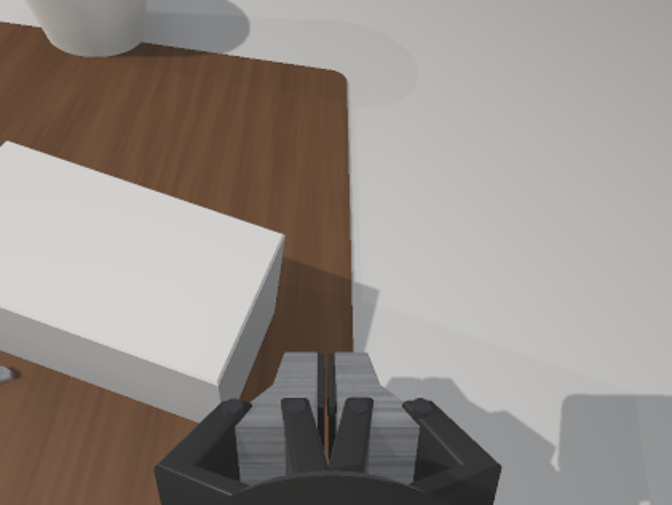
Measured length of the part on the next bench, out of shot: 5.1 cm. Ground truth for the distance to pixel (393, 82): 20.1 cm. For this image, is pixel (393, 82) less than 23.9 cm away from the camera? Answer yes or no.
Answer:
Yes.
